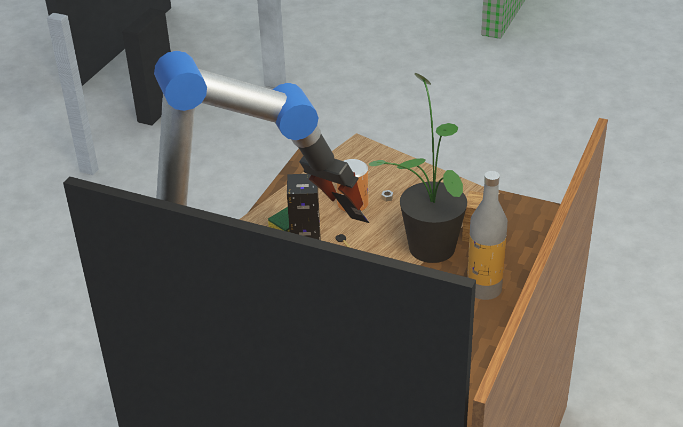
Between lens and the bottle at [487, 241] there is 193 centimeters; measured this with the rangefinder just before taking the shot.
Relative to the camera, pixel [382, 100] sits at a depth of 365 centimeters.
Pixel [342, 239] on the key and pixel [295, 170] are 26 centimeters apart.
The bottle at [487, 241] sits 193 centimeters from the camera.
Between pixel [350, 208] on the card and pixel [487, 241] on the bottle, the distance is 25 centimeters.
